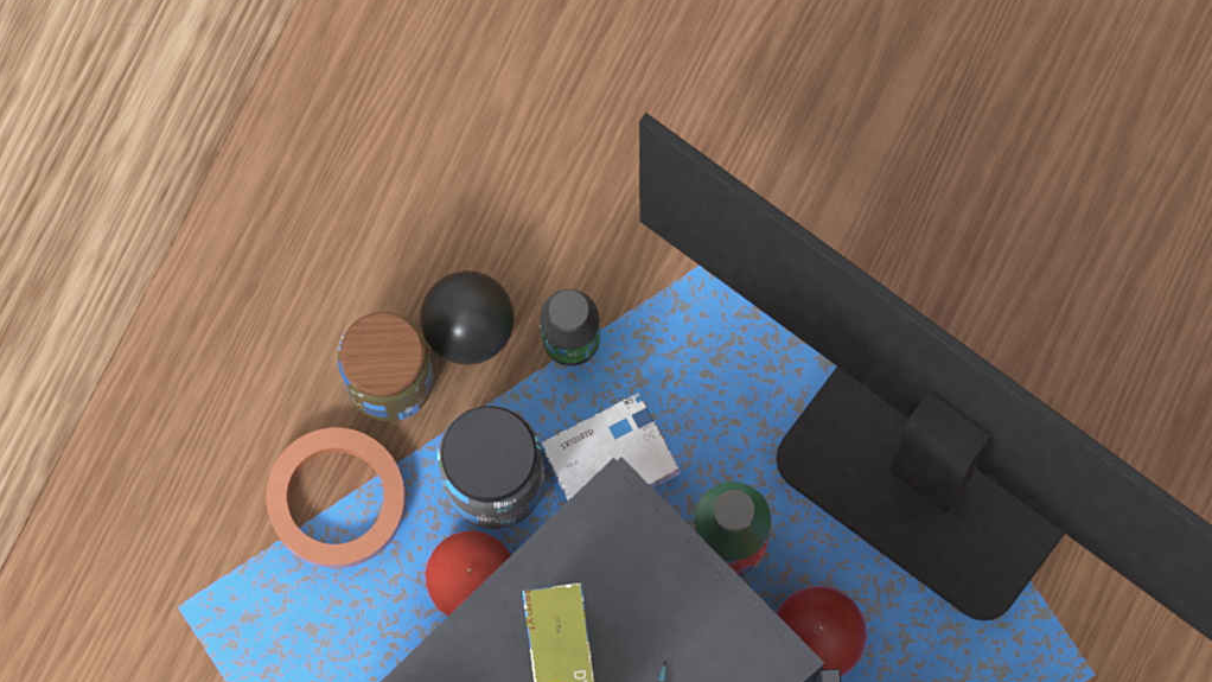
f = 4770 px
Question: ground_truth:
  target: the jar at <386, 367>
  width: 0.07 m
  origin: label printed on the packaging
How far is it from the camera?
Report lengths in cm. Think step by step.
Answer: Physical size ≈ 7.0 cm (from the question)
Edges: (344, 380), (428, 352)
Size in the image = sqrt((428 - 344)^2 + (380 - 352)^2) = 89 px
Depth = focal length * physical size / size in the image = 4770 * 7.0 / 89 = 375.2 cm
